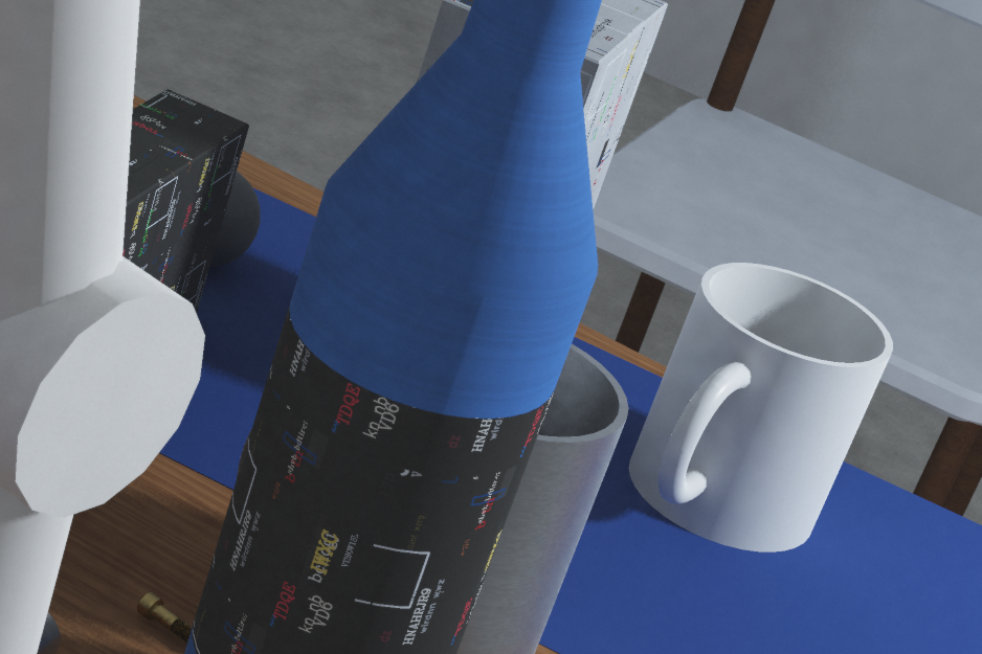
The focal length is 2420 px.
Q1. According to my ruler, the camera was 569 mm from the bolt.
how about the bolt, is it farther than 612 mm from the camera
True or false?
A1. false

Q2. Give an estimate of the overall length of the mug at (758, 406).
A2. 82 mm

